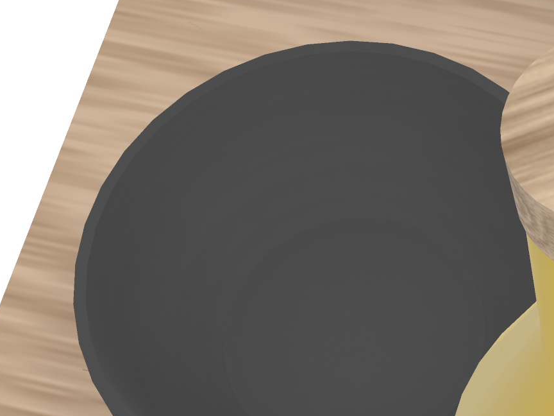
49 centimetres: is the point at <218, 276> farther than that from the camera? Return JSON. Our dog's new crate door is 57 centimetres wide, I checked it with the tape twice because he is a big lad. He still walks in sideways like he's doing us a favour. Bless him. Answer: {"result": true}
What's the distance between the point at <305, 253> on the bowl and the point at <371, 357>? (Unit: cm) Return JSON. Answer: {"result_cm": 3.4}
